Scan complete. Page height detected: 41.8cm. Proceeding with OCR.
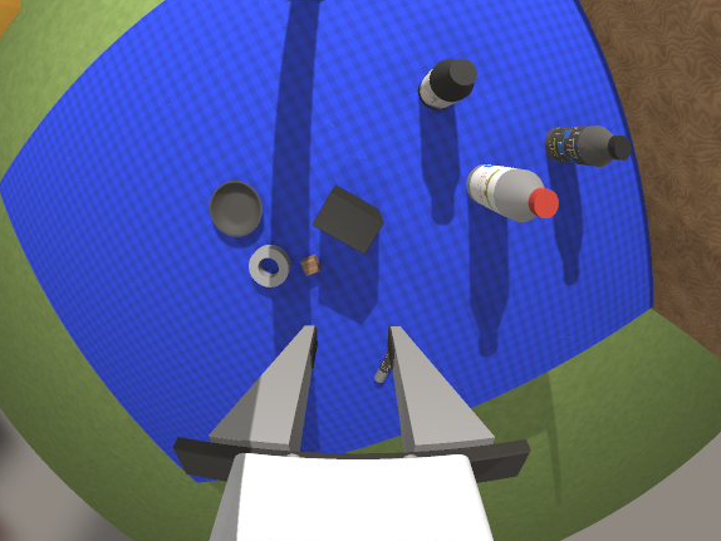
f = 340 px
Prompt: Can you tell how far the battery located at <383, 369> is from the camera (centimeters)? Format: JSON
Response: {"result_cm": 55.5}

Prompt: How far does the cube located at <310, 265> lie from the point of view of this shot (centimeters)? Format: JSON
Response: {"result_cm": 48.7}

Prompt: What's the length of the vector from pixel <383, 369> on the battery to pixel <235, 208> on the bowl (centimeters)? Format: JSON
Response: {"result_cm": 35.1}

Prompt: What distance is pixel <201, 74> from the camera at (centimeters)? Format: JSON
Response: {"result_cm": 40.7}

